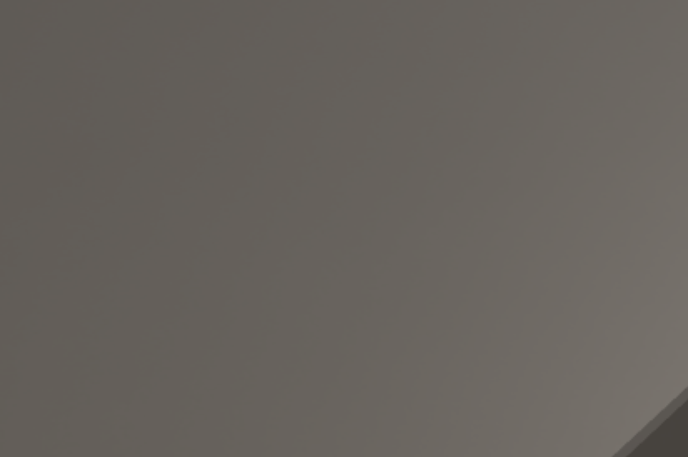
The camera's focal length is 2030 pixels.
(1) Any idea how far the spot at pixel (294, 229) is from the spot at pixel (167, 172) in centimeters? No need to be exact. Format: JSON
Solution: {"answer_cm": 2}
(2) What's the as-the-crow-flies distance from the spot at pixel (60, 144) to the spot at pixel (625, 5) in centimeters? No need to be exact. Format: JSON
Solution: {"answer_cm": 8}
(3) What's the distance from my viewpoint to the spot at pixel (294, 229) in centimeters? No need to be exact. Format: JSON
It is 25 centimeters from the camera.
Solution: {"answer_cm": 25}
